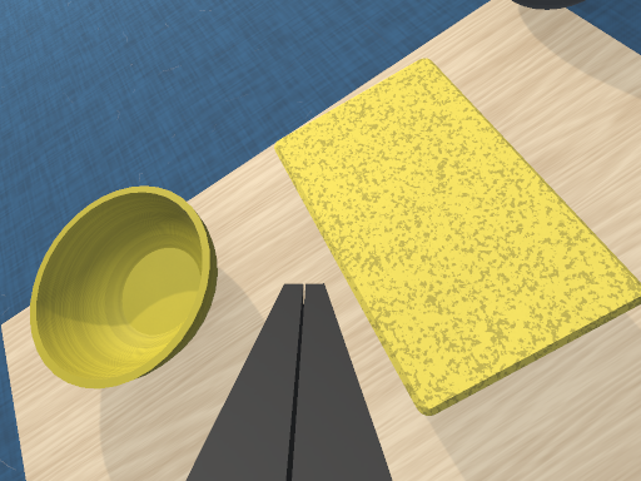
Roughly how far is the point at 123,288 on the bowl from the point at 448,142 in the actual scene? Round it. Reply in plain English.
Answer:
It comes to 16 centimeters.
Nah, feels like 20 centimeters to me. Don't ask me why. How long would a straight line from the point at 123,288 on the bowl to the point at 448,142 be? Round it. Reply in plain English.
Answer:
Straight line: 16 centimeters.
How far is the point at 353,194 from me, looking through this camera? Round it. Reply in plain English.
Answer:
I'd say 11 centimeters.
